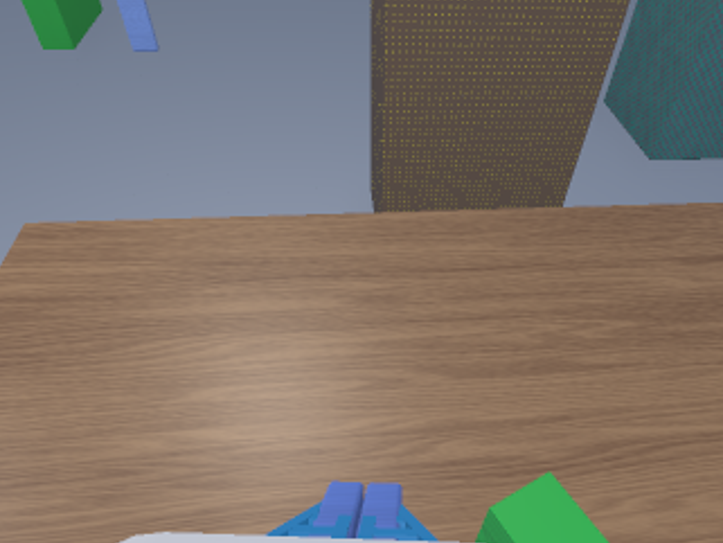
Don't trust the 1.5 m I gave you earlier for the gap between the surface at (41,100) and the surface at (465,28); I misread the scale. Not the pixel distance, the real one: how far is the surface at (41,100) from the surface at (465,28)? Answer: 1.969 m
